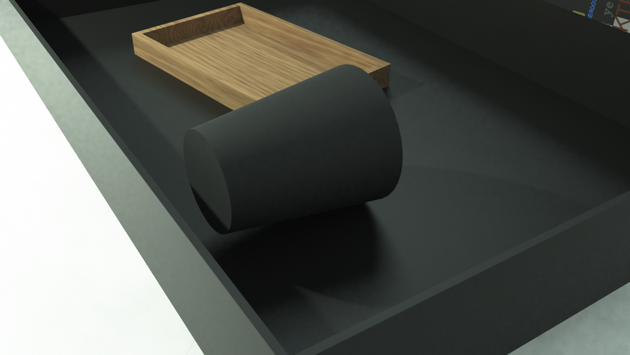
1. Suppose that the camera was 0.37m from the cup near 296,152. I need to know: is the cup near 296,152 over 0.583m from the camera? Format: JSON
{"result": false}
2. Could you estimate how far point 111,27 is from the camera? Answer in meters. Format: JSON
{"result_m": 0.706}
